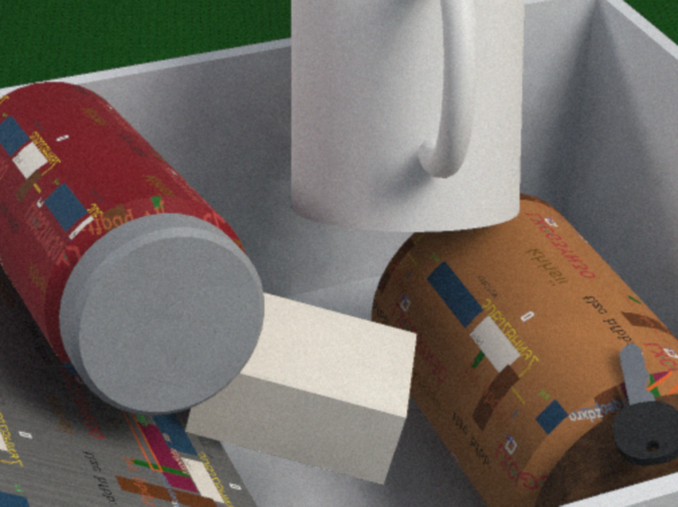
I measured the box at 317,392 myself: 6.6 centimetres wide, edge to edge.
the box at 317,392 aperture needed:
6.6 centimetres
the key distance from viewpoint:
67.4 centimetres
